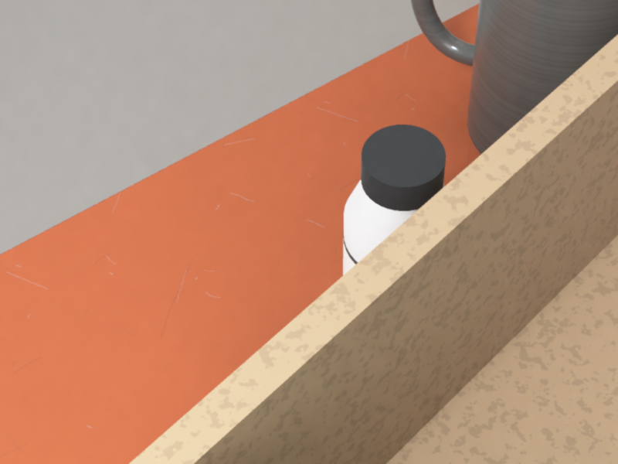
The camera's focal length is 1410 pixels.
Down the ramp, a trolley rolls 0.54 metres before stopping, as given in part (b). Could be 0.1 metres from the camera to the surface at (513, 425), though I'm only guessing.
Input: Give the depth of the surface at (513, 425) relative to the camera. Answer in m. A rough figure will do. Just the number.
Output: 0.55
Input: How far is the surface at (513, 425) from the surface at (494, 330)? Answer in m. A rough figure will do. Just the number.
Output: 0.04
